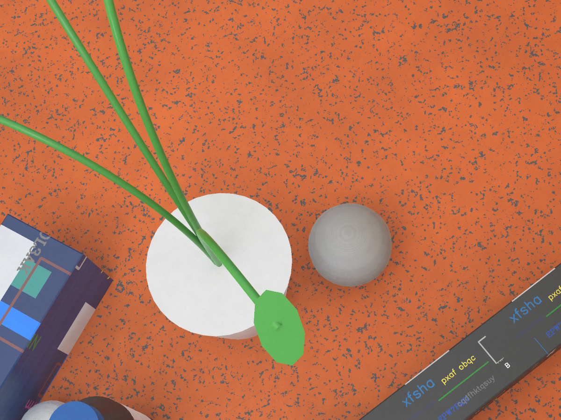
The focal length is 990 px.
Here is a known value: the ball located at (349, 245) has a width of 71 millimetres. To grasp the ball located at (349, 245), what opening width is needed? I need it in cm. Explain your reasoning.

Physical span ≈ 7.1 cm, as given
There's nothing to calculate: the width is 7.1 cm.
